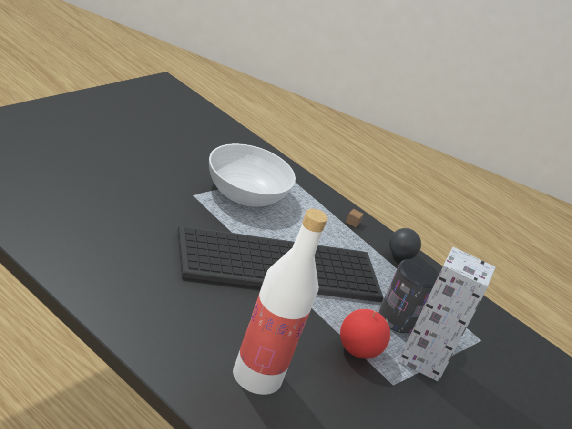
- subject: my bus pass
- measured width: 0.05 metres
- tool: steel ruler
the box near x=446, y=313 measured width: 0.07 metres
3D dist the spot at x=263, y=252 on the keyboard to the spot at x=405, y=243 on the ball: 0.28 metres
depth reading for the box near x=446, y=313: 1.42 metres
